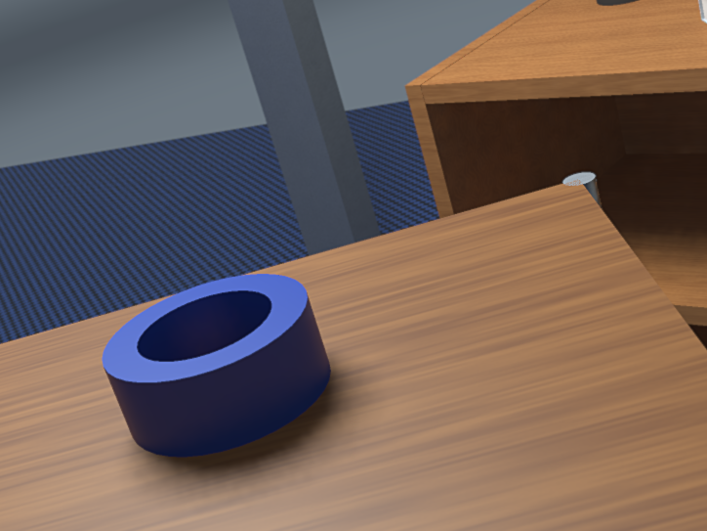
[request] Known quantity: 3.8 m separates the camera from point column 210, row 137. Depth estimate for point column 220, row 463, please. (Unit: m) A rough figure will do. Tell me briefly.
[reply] Depth: 0.19 m.
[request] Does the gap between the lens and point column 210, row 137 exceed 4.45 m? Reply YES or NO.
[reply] NO.
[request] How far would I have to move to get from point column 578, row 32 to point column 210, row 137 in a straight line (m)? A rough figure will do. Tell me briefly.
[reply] 3.07 m
